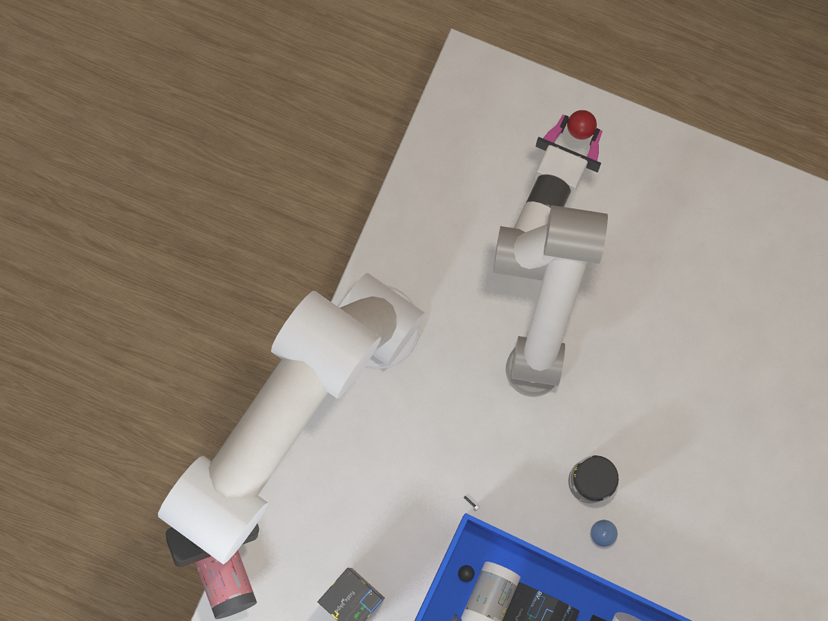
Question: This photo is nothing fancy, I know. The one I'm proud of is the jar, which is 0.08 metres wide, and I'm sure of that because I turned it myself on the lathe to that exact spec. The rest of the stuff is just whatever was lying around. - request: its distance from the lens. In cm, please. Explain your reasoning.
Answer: Actual size ≈ 8.0 cm (your figure)
Edge pixels: (569, 487), (617, 471)
Size in pixels = √((617 − 569)² + (487 − 471)²) = 51 px
Focal length ≈ 1550 px
Depth = focal length × actual size / size in pixels = 1550 × 8.0 / 51 = 243.1 cm
